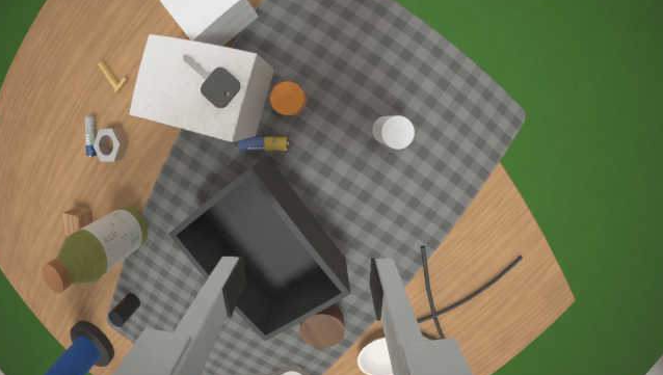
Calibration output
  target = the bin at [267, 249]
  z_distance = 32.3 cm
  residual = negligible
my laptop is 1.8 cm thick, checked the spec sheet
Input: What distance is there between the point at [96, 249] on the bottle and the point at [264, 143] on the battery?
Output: Around 19.2 cm.
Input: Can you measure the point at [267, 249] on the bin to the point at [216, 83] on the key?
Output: Around 18.4 cm.
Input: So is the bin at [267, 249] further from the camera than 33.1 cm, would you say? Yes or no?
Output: No.
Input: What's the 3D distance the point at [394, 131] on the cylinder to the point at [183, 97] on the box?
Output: Around 17 cm.
